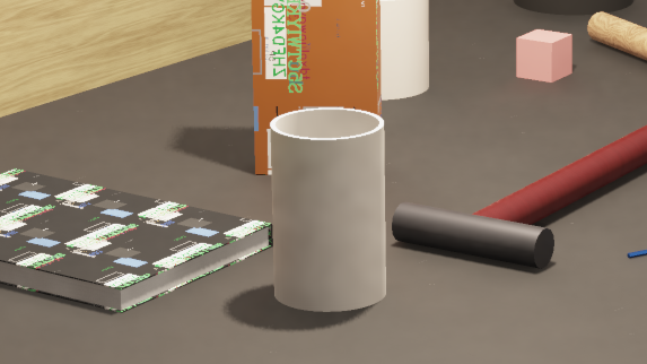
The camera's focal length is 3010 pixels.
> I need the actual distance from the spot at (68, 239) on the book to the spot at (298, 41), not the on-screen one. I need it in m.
0.25 metres
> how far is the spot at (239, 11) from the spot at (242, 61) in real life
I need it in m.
0.58 metres
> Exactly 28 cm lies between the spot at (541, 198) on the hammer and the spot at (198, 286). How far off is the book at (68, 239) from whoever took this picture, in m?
2.19 metres
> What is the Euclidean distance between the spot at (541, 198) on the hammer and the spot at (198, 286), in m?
0.28 metres
